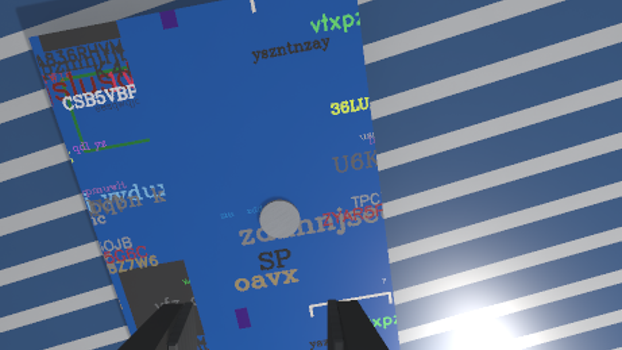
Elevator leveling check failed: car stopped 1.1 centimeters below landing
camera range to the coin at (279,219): 23.1 centimeters
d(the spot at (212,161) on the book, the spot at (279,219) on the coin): 4.6 centimeters
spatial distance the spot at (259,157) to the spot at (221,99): 3.4 centimeters
